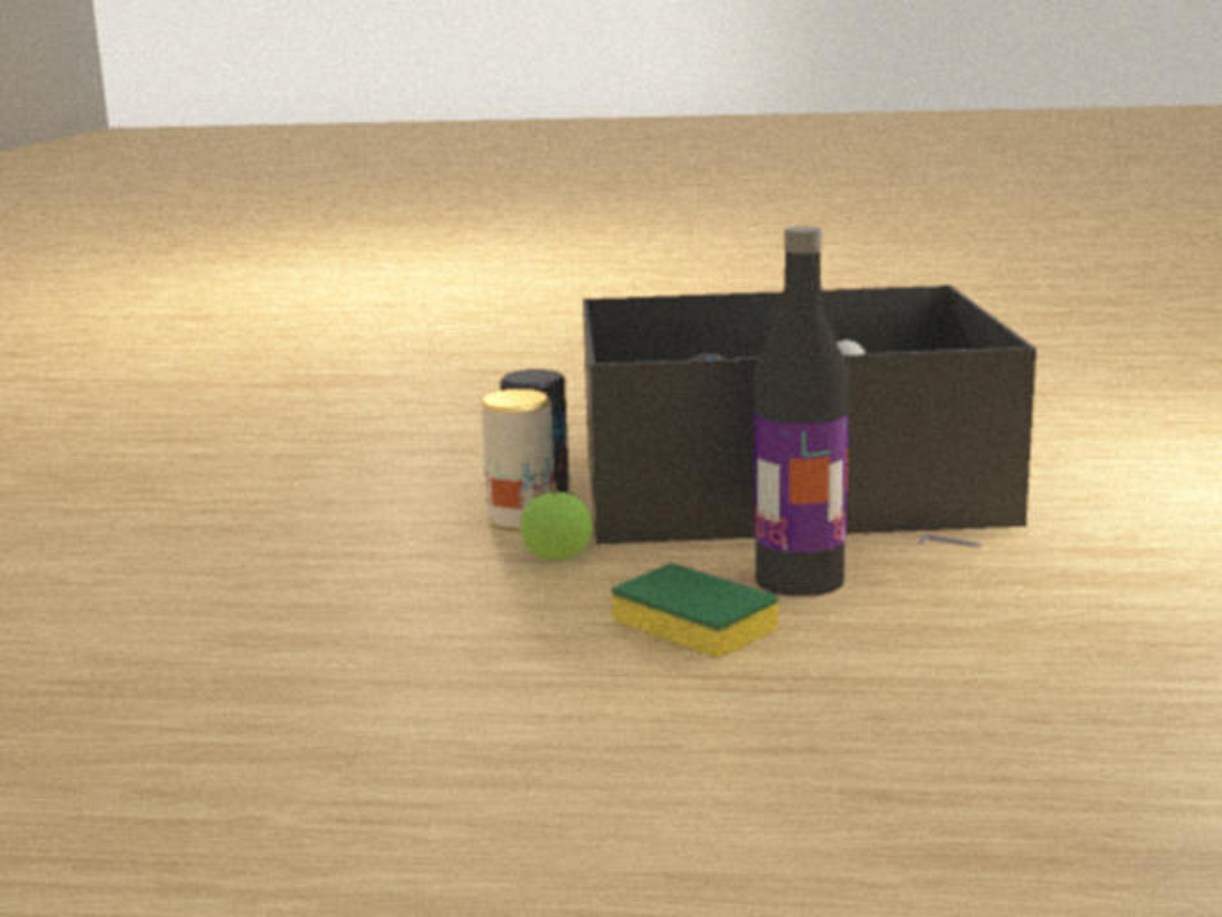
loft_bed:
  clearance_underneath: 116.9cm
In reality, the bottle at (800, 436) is 7.4cm wide.
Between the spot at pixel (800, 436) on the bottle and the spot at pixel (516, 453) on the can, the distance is 30.6cm.
